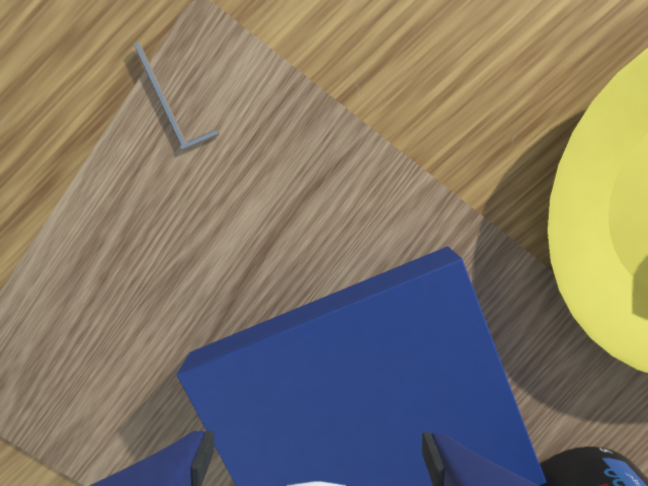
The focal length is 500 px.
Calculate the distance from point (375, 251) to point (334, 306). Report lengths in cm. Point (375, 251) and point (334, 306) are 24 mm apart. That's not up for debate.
That's given as 2.4 cm.
